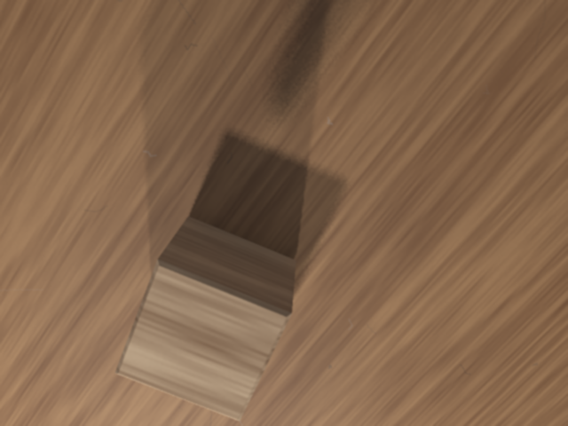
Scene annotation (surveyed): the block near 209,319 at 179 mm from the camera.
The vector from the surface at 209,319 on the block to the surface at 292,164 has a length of 69 mm.
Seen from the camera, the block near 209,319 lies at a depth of 179 mm.
